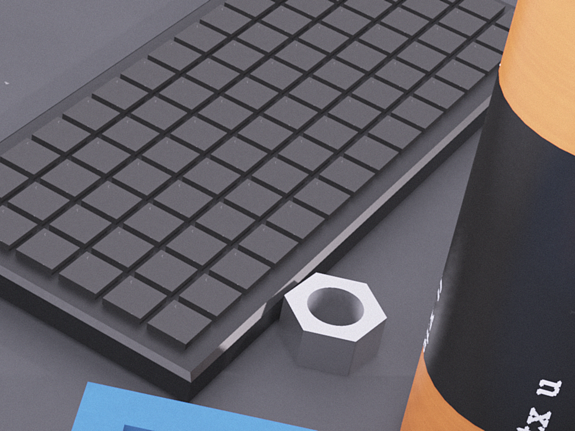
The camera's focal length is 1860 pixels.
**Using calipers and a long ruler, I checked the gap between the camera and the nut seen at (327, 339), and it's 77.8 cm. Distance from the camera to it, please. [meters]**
0.778 meters

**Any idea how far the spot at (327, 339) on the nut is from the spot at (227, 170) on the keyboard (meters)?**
0.114 meters

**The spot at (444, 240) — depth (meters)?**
0.873 meters

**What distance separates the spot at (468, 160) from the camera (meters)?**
0.926 meters

